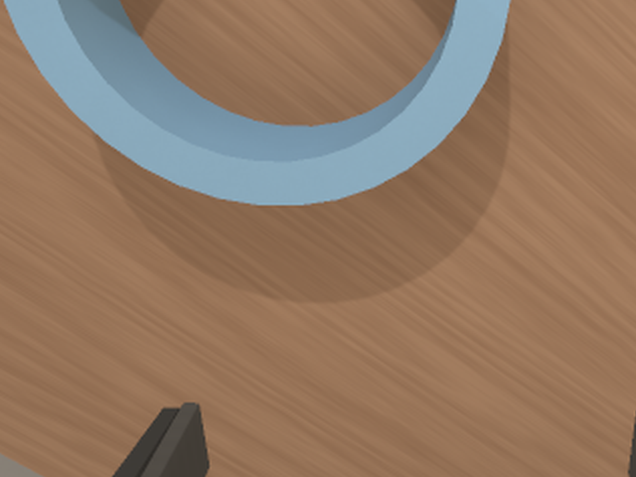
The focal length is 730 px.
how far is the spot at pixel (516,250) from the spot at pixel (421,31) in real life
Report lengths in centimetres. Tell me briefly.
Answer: Just about 6 centimetres.
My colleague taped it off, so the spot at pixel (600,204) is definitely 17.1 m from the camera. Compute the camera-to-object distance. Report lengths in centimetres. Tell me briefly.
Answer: 17.1 m can't be right. It looks like about 17.1 centimetres.
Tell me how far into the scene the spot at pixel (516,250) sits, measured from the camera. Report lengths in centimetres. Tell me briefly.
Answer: It's about 18.1 centimetres away.
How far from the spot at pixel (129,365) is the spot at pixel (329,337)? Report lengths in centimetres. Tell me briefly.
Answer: Straight line: 5.6 centimetres.
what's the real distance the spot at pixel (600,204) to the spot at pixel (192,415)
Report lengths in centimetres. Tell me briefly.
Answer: My estimate is 11.3 centimetres.
